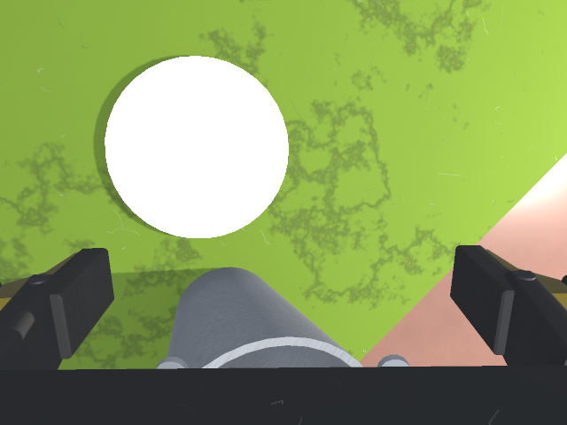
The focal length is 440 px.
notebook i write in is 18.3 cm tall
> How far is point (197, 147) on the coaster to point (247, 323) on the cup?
roughly 10.9 cm
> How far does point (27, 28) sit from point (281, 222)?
That's roughly 15.7 cm.
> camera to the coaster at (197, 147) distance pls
23 cm from the camera.
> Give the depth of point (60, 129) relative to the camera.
It's roughly 21.5 cm from the lens.
